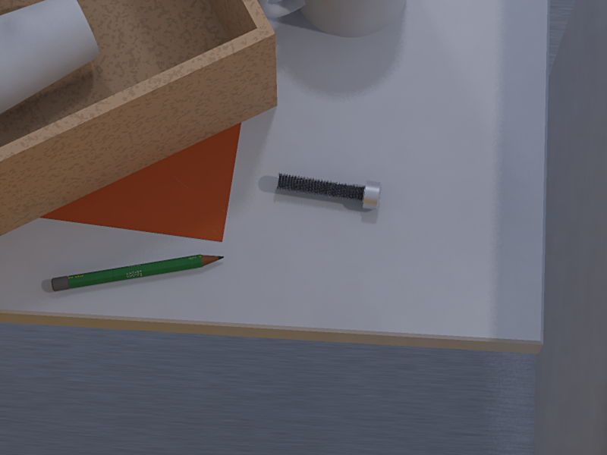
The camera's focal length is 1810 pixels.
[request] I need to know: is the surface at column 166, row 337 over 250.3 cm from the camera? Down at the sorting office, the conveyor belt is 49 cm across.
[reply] nope
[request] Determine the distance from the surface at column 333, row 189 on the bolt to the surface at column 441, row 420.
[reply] 92.3 cm
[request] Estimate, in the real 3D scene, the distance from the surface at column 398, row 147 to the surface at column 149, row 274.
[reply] 18.8 cm
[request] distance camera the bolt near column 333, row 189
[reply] 119.5 cm
